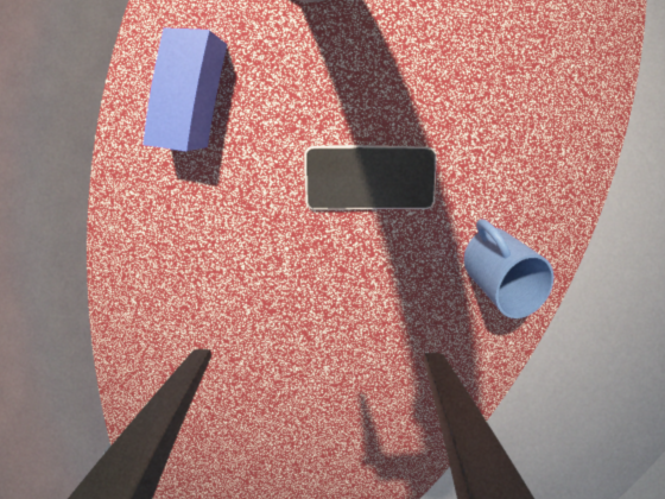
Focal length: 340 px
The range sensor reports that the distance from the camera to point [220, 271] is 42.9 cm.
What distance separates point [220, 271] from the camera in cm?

42.9 cm

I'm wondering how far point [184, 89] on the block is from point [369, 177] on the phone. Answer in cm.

22.4 cm

